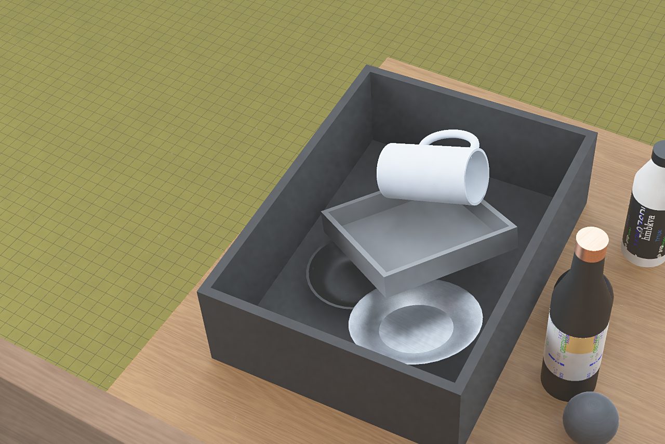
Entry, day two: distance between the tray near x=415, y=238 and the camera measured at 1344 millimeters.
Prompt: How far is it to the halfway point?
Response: 672 millimeters

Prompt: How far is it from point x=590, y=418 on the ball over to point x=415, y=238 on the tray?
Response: 307 millimeters

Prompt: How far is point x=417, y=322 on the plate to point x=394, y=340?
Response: 38 millimeters

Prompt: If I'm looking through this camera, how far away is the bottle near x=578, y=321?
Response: 1127 millimeters

